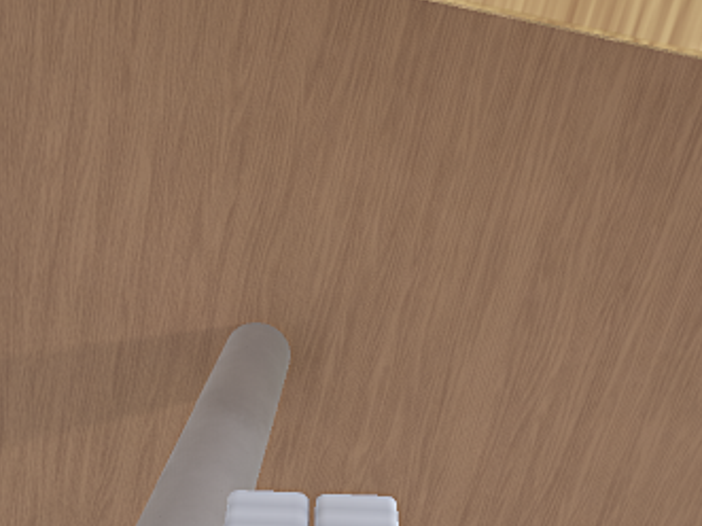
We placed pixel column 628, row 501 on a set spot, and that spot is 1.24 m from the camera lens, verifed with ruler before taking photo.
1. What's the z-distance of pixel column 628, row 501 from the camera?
1.24 m
